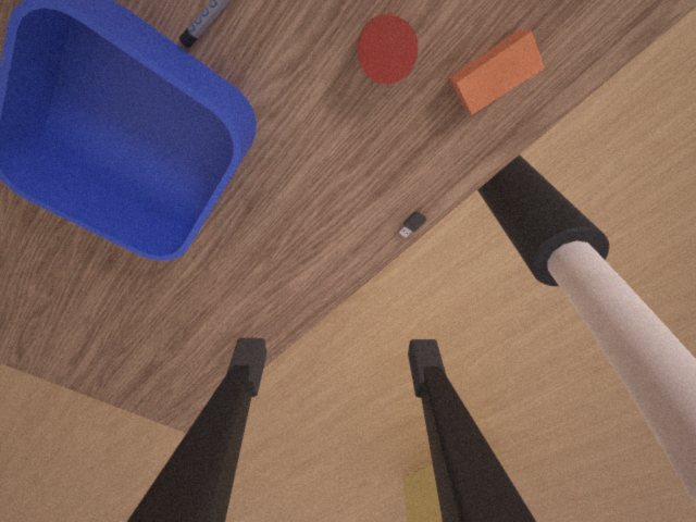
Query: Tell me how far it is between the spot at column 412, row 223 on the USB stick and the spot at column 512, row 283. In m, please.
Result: 1.052 meters
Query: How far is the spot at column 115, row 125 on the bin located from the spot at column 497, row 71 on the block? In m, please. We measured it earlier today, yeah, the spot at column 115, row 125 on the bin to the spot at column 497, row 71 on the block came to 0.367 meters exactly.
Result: 0.367 meters
